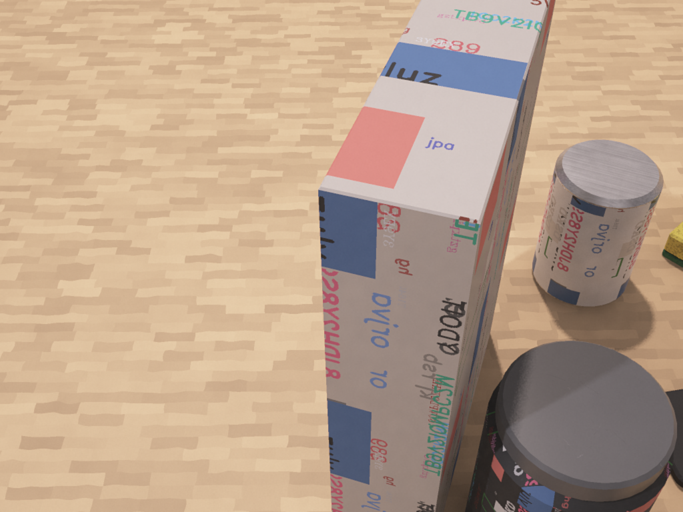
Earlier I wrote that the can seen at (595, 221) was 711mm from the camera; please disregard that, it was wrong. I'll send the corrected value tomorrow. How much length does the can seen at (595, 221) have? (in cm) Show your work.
Depth: about 58.5 cm
Endpoints: (562, 301), (621, 143)
Apparent size = sqrt((621 - 562)^2 + (301 - 143)^2) = 169 px
Focal length: about 790 px
True size = depth * apparent size / focal length = 58.5 * 169 / 790 = 12.5 cm
